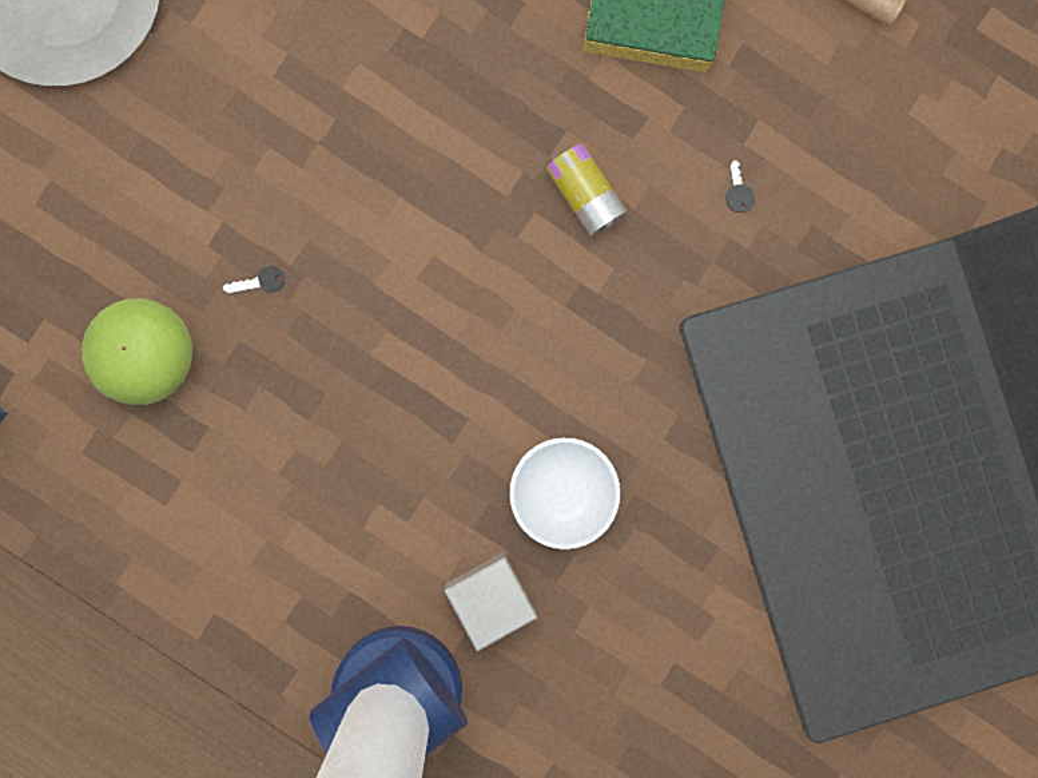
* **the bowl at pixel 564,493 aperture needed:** 8 cm
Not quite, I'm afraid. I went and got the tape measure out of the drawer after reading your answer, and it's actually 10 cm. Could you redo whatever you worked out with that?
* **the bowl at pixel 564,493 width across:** 10 cm
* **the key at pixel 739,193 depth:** 127 cm
